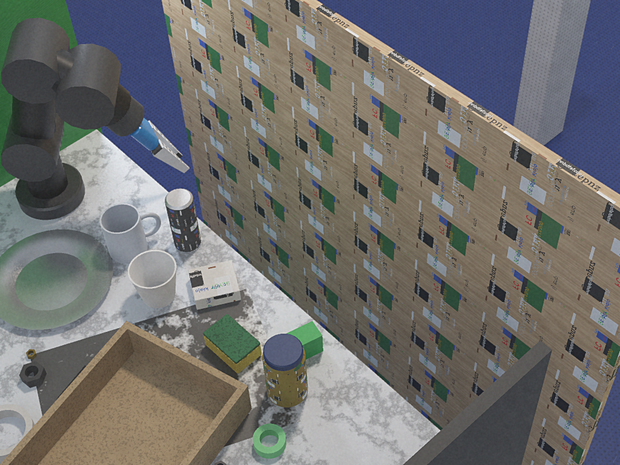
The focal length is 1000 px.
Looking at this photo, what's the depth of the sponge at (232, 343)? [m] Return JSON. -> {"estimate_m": 1.76}
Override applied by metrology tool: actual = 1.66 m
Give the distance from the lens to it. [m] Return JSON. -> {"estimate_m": 1.66}
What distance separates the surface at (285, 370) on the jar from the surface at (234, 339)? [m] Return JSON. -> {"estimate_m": 0.16}
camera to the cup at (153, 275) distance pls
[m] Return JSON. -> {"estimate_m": 1.78}
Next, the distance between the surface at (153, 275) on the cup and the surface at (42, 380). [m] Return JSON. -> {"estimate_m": 0.27}
